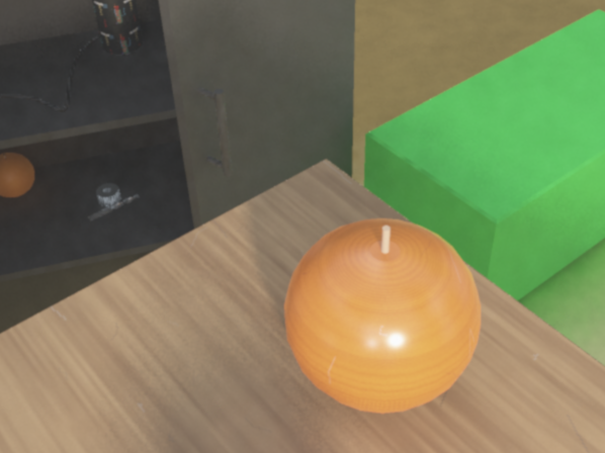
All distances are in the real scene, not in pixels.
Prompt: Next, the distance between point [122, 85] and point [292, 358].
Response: Approx. 1058 mm.

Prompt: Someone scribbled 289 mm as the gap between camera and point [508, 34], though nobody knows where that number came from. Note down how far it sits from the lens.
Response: Approx. 1907 mm.

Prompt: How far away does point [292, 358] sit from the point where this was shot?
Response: Approx. 330 mm.

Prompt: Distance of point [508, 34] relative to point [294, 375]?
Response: Approx. 1718 mm.

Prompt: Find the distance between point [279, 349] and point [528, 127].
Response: Approx. 1035 mm.

